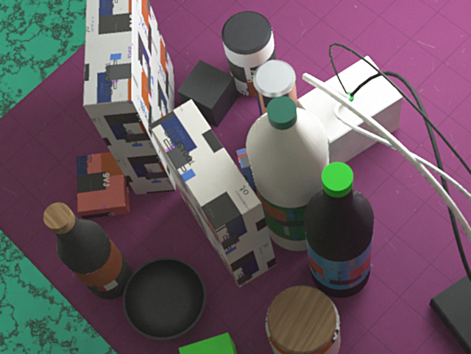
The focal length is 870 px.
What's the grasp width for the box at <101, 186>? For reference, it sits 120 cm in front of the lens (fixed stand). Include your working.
Depth = 120.0 cm (from the question)
Endpoints: (77, 188), (127, 181)
Span in pixels = √((127 − 77)² + (188 − 181)²) = 50 px
Actual span = depth × span in pixels ÷ focal length = 120.0 × 50 ÷ 870 = 6.9 cm
